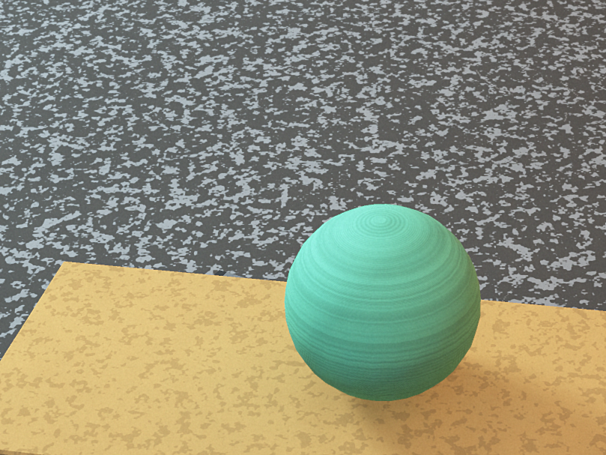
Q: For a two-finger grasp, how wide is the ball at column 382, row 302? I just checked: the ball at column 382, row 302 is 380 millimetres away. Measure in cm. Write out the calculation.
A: Depth ≈ 38.0 cm (from the question)
Edge pixels: (285, 302), (480, 302)
Apparent size = 480 - 285 = 195 px
Focal length ≈ 1410 px
Real size = depth × apparent size / focal length = 38.0 × 195 / 1410 = 5.3 cm
